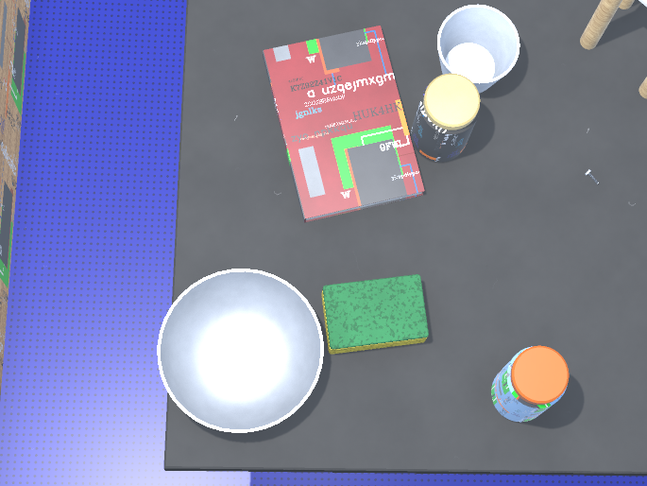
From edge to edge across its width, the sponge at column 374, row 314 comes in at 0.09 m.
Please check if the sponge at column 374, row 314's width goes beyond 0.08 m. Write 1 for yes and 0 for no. 1
